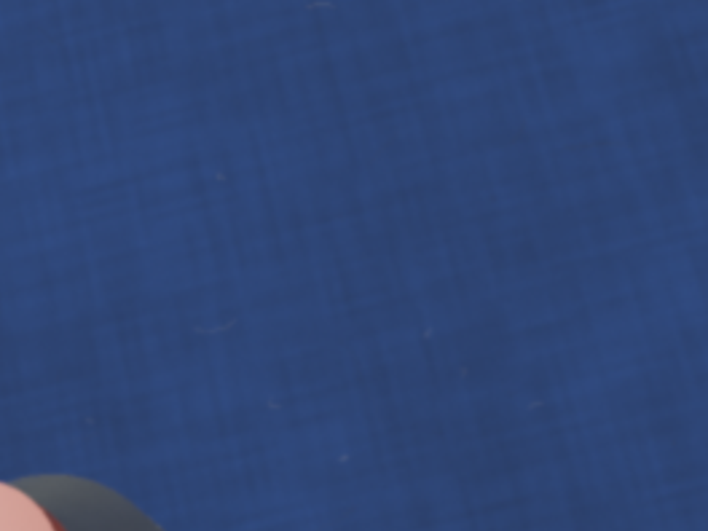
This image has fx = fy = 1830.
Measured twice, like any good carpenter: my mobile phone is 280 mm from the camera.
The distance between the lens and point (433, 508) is 445 mm.
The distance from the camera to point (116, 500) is 338 mm.
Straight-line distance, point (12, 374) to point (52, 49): 90 mm.
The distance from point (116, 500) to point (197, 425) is 119 mm.
